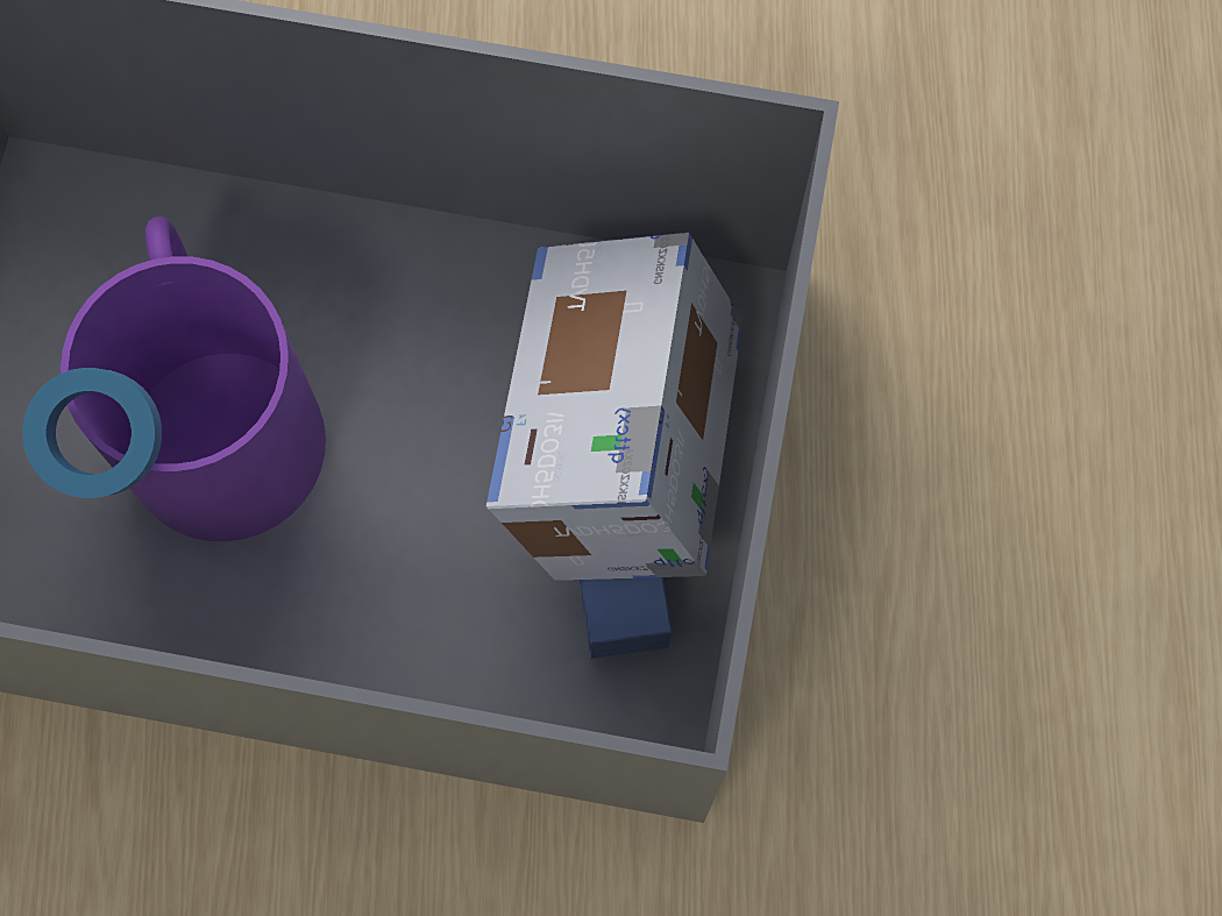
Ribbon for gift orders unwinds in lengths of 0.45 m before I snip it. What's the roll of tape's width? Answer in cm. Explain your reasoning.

Distance ≈ 77.6 cm
Endpoints: (22, 432), (161, 432)
Span in pixels = 161 − 22 = 139 px
Focal length ≈ 2040 px
True span = distance × span in pixels ÷ focal length = 77.6 × 139 ÷ 2040 = 5.3 cm
